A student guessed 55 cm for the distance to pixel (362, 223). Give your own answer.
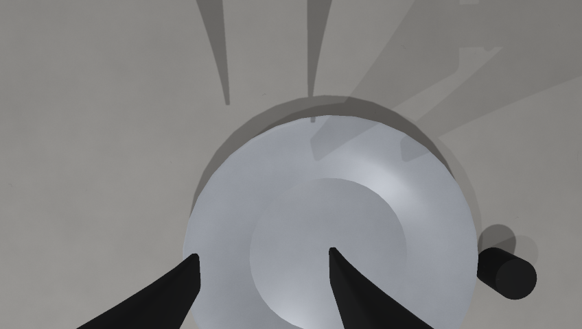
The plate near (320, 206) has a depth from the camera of 22 cm.
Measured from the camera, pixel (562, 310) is 24 cm away.
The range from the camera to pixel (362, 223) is 22 cm.
